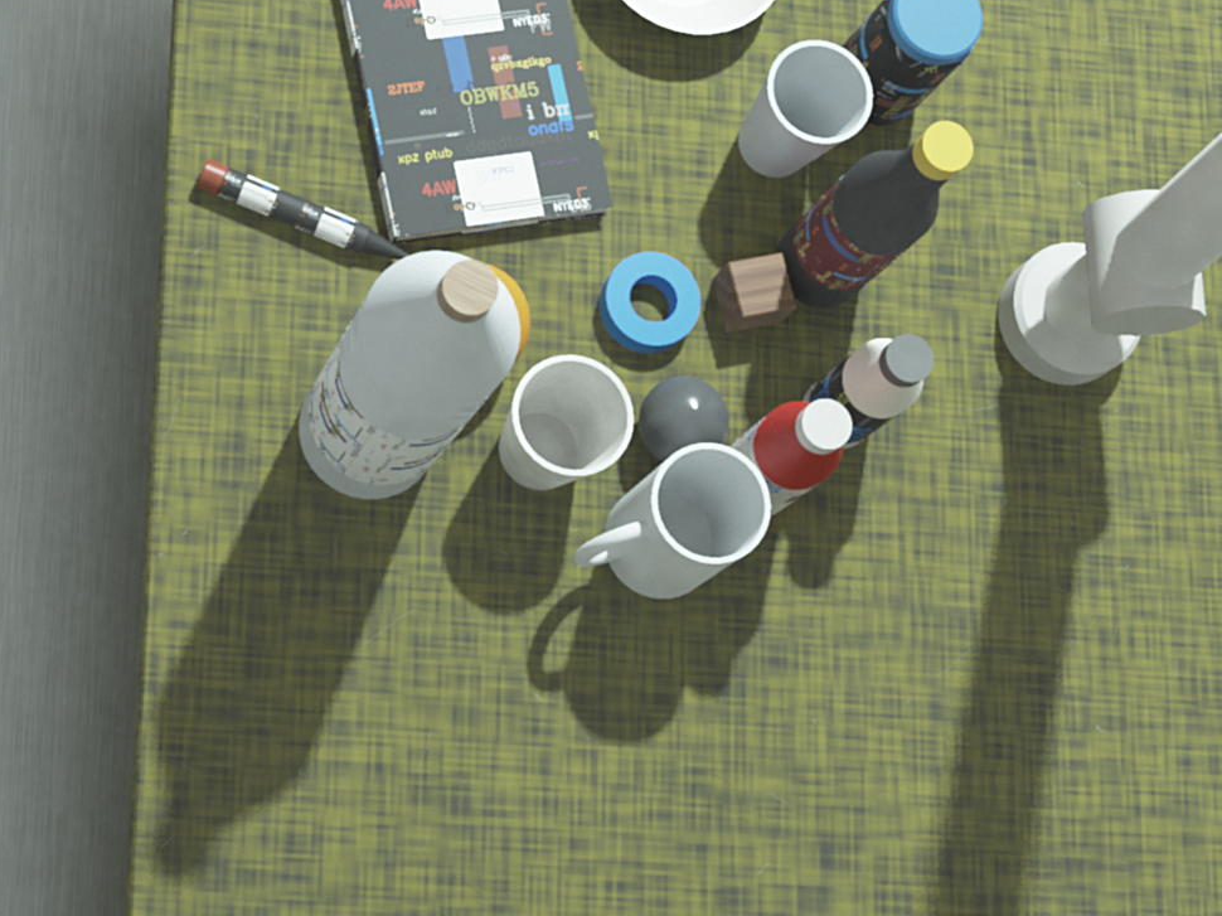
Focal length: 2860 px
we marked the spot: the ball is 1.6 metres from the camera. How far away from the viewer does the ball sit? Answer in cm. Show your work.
Distance from the camera = 160.0 cm (from the question)
Answer: 160.0 cm
